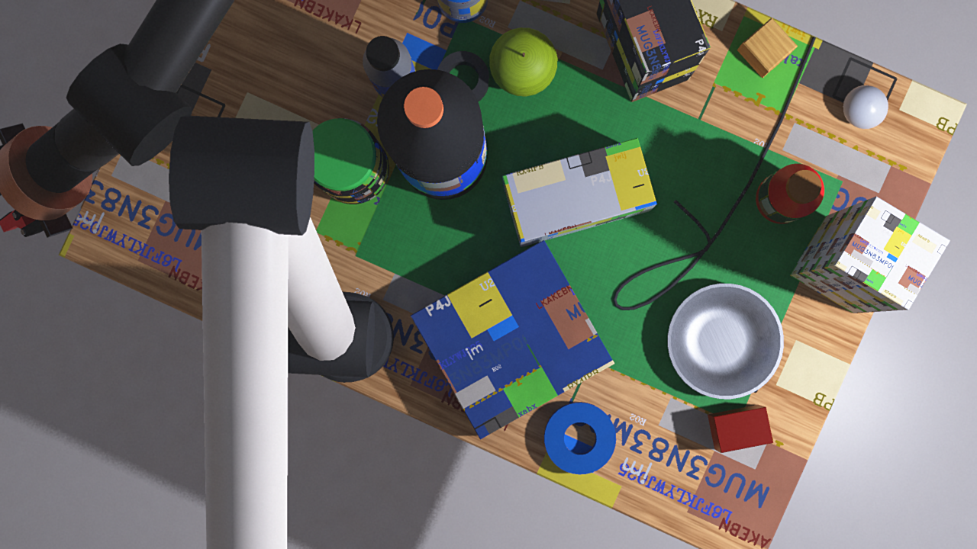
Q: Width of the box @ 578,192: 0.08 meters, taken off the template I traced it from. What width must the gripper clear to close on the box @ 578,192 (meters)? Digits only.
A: 0.08
